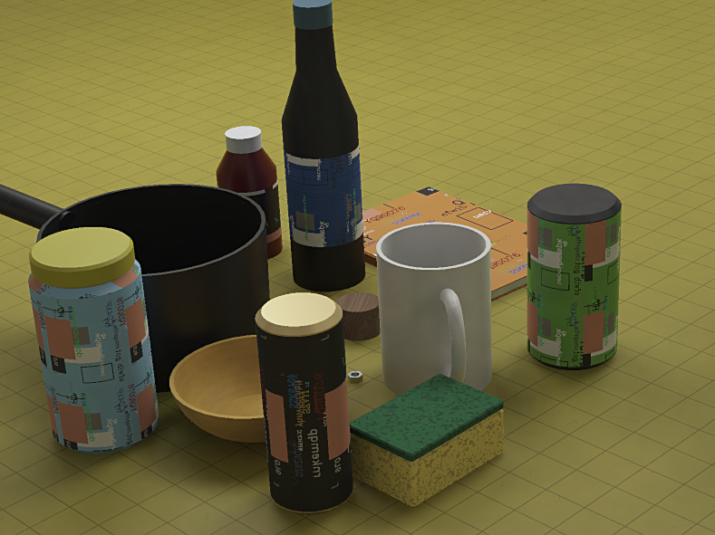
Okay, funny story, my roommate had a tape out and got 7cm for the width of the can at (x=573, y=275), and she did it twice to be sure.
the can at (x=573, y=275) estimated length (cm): 14
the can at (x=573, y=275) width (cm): 7
